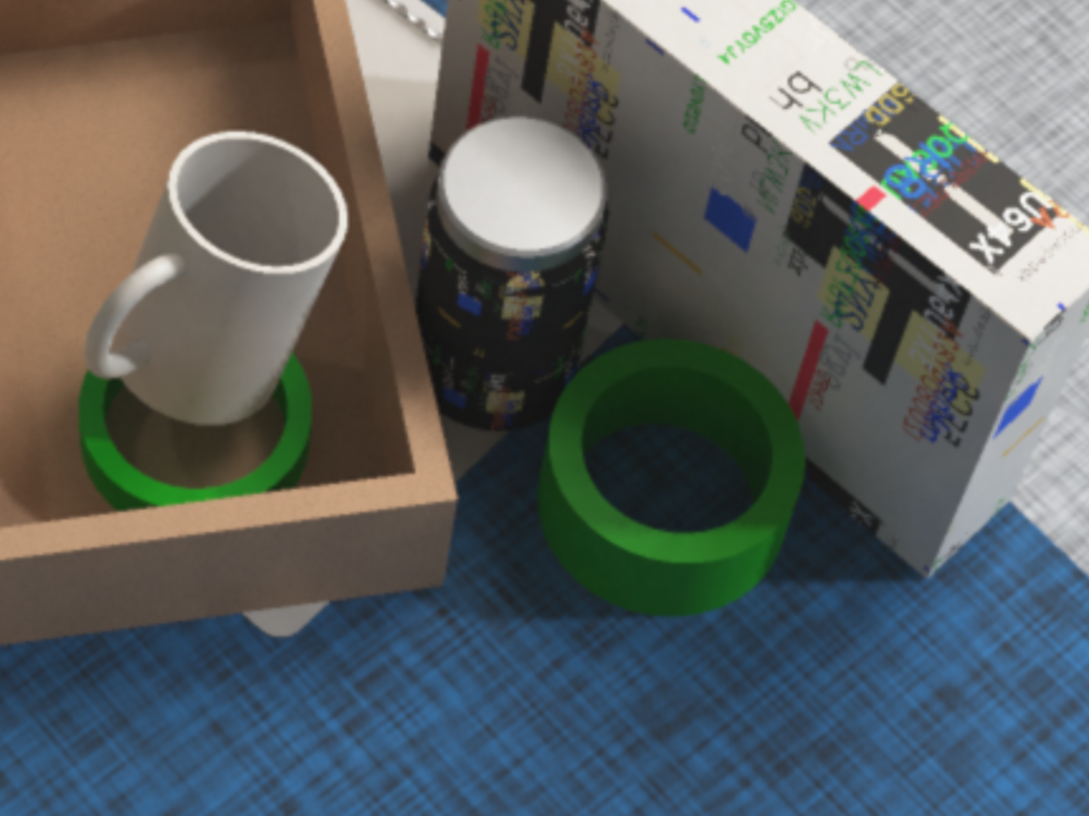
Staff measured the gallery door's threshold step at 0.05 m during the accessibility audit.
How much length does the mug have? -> My estimate is 0.12 m.
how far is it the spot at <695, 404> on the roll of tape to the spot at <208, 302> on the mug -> They're about 0.22 m apart.
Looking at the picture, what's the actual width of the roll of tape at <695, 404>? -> That'd be about 0.1 m.
